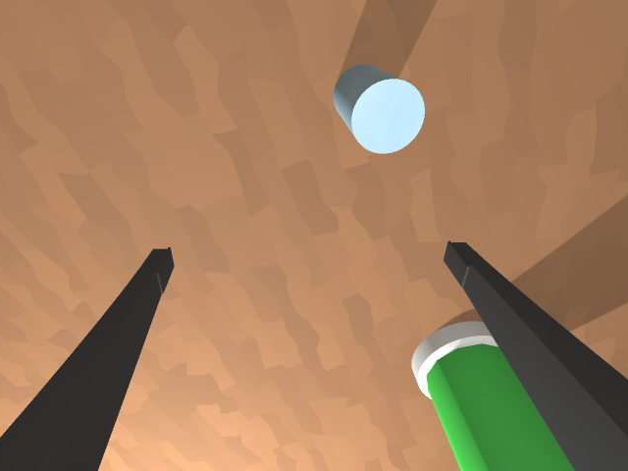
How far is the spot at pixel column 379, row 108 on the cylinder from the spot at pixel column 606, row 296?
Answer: ~28.9 cm.
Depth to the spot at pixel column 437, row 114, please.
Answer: ~23.8 cm.
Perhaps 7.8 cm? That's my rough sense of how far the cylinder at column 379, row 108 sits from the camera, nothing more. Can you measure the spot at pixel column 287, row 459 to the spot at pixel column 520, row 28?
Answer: ~45.1 cm.
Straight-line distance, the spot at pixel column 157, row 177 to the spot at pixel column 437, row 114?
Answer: ~18.6 cm.
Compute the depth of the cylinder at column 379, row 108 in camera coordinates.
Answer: ~17 cm.
